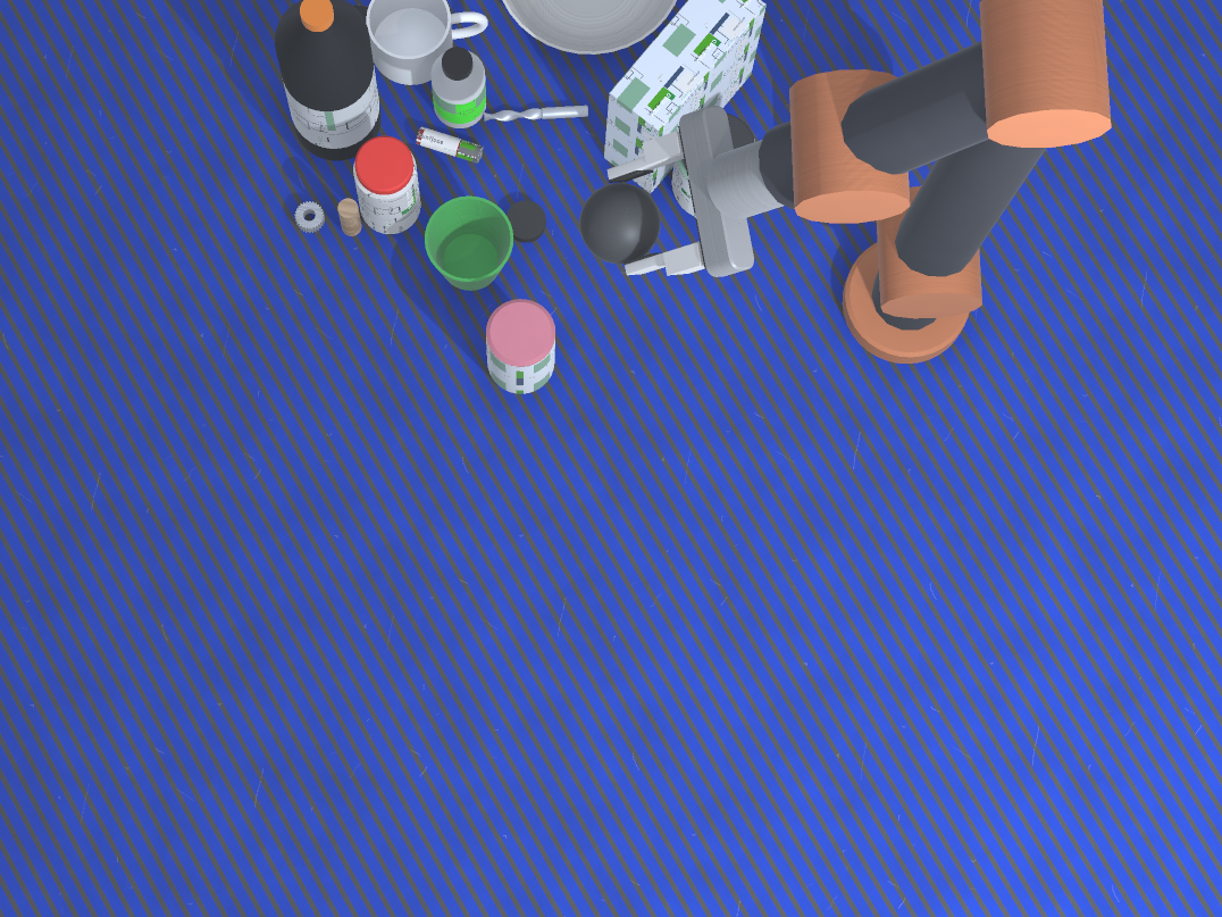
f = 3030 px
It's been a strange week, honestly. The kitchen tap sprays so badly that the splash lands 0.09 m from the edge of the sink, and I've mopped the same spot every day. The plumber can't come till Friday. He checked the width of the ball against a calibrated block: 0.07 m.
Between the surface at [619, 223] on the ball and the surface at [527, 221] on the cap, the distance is 0.34 m.
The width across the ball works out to 0.07 m.
